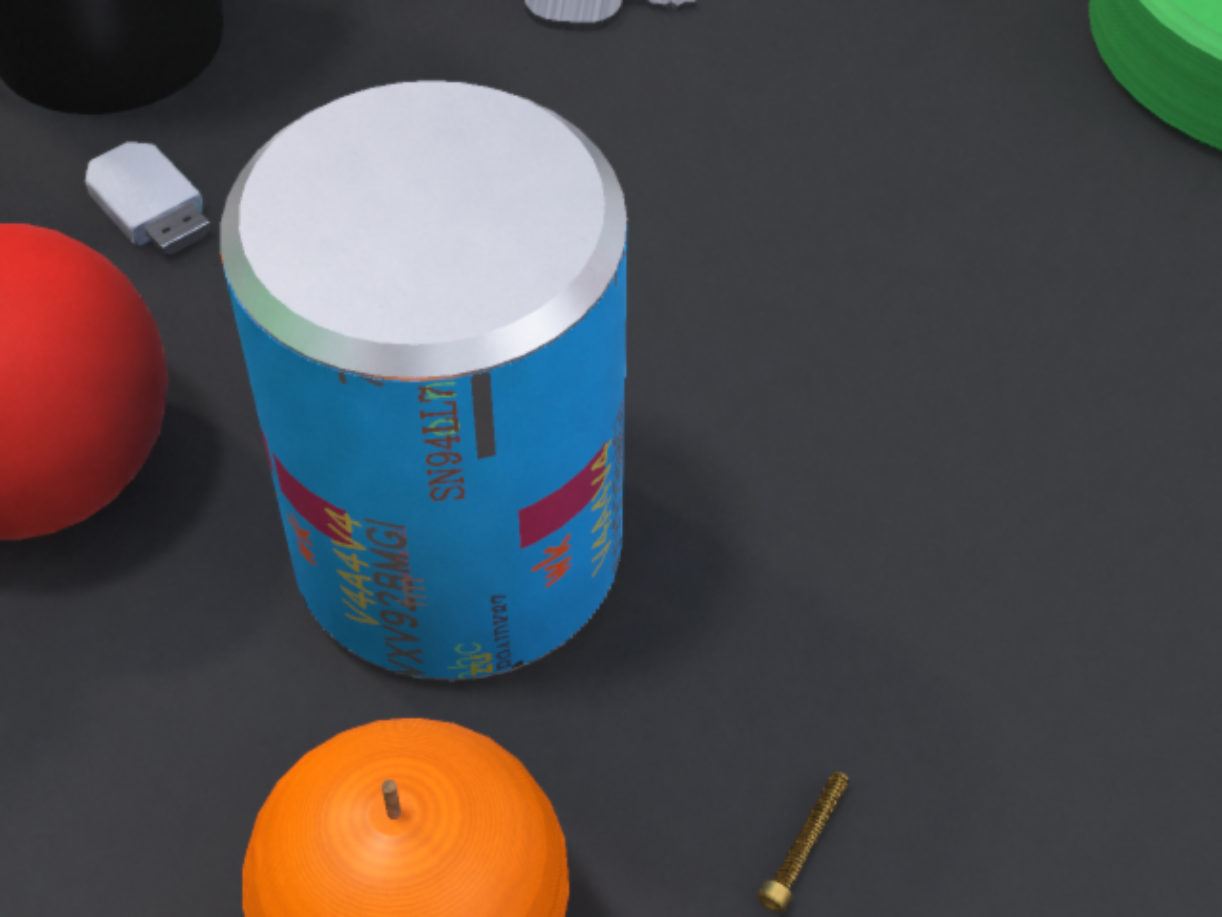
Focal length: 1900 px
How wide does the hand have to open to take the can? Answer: 7.1 cm
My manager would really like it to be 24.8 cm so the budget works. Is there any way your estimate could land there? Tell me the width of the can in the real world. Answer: 7.1 cm
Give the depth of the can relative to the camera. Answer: 32.5 cm
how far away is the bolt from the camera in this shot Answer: 38.3 cm
